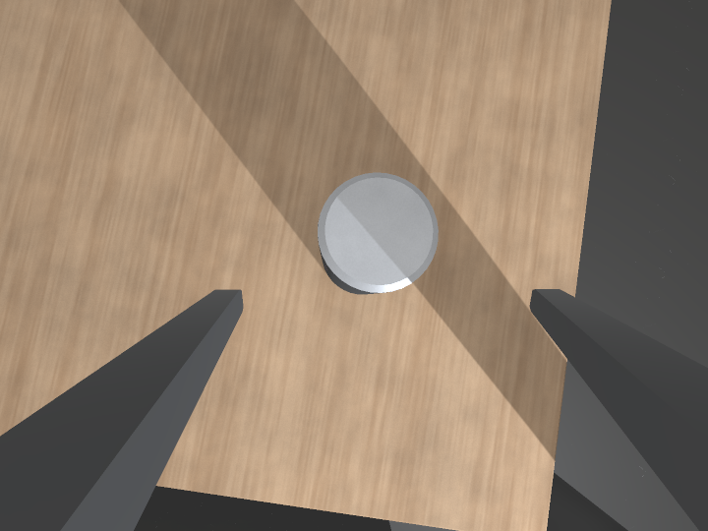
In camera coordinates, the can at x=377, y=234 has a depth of 8.4 inches.
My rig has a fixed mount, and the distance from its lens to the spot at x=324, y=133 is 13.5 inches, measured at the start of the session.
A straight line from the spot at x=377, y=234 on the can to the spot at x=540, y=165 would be 8.5 inches long.
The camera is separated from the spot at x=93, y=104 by 13.1 inches.
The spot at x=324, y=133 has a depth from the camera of 13.5 inches.
